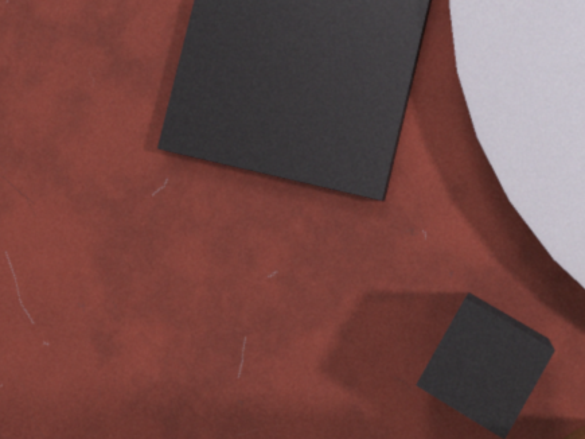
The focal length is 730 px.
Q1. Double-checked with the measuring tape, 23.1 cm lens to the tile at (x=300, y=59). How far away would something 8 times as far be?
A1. 184.8 cm

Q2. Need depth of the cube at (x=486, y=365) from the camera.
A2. 19.1 cm

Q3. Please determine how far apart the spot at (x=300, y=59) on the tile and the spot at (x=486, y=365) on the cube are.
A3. 10.9 cm

